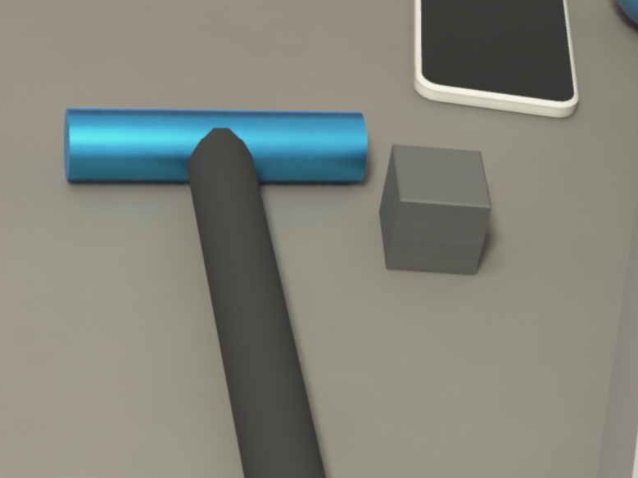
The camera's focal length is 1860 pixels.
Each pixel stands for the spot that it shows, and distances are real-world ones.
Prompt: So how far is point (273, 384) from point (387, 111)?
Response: 198 millimetres

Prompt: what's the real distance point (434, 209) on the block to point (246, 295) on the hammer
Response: 82 millimetres or so.

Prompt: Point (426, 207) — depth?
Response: About 658 millimetres.

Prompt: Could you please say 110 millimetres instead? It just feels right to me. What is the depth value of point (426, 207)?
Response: Depth: 658 millimetres.

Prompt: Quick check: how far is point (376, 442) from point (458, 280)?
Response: Around 92 millimetres.

